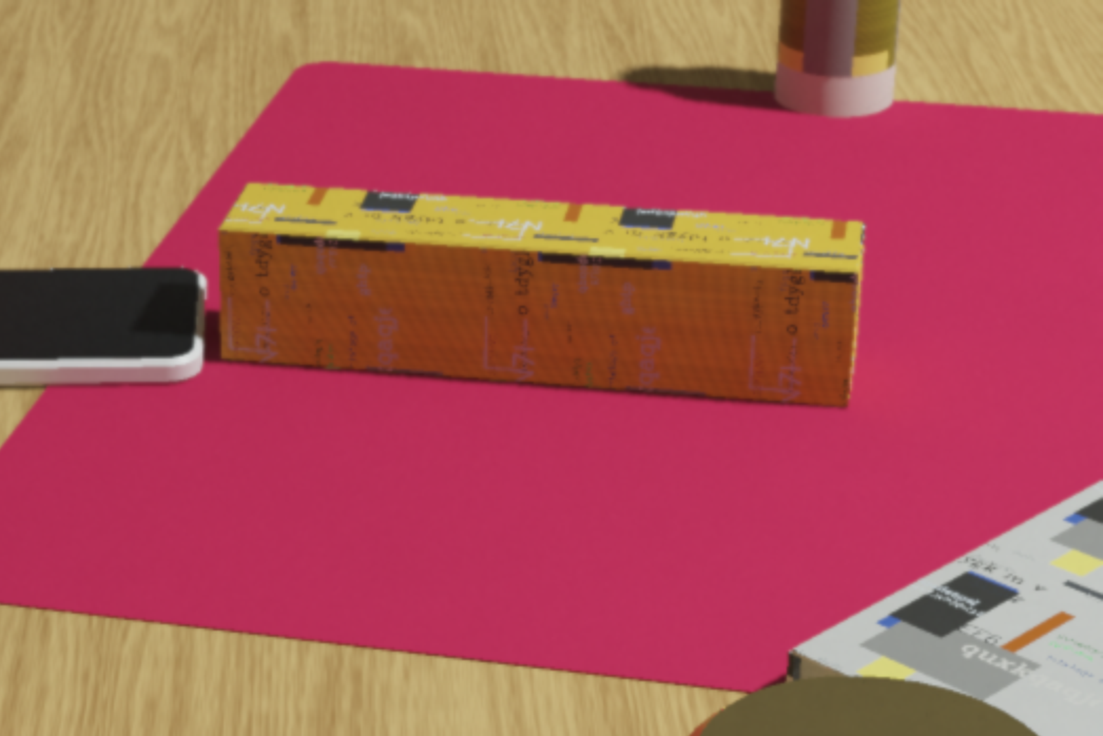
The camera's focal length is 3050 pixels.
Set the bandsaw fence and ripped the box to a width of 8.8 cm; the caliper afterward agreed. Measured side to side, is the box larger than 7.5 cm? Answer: Yes
